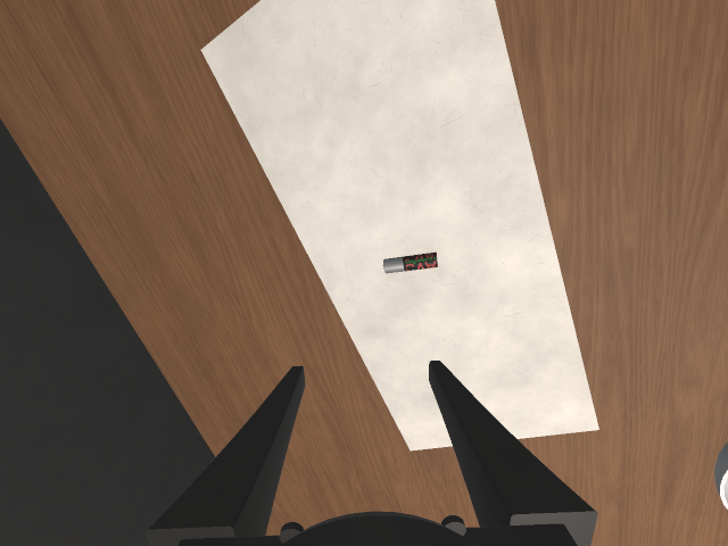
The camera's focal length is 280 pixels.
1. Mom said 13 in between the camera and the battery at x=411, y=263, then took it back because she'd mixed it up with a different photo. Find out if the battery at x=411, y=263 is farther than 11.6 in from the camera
no
